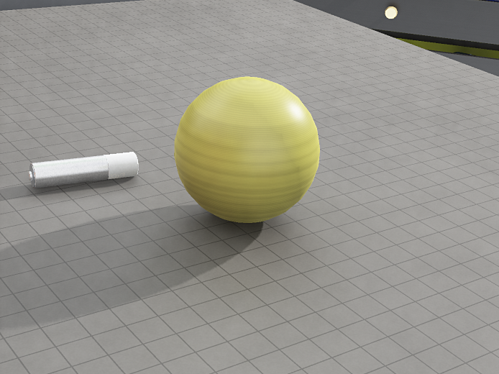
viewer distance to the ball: 324 mm
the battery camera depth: 374 mm
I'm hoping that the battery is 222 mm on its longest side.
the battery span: 46 mm
